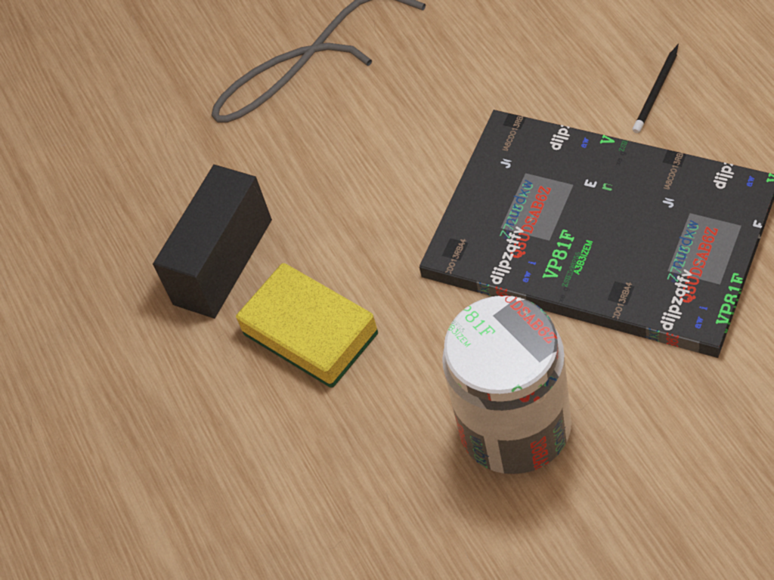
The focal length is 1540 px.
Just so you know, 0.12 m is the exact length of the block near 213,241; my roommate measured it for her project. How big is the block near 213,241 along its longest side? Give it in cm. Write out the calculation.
Real size ≈ 12.0 cm (from the question)
No estimate is needed, so the answer is 12.0 cm.
